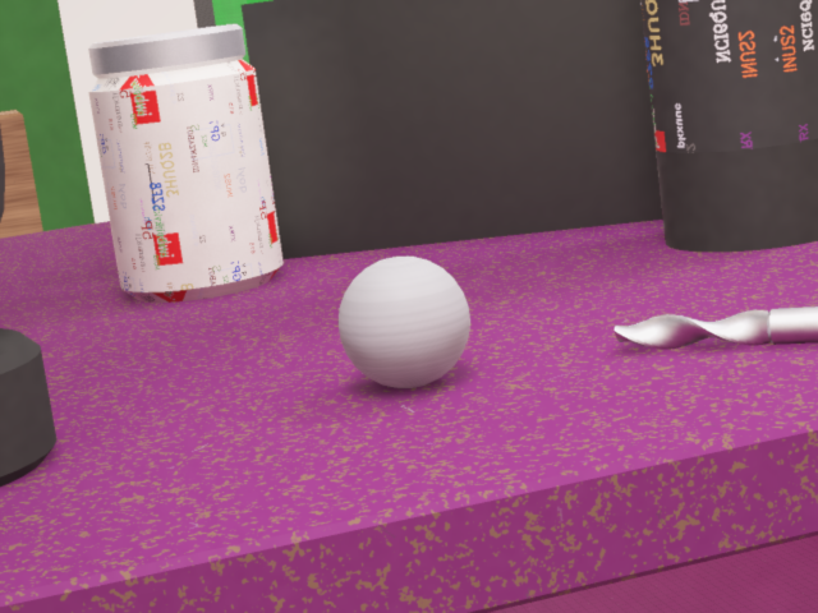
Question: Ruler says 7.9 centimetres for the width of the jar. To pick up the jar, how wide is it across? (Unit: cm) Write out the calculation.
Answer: Physical span: about 7.9 cm (given)
There's nothing to calculate: the width is 7.9 cm.
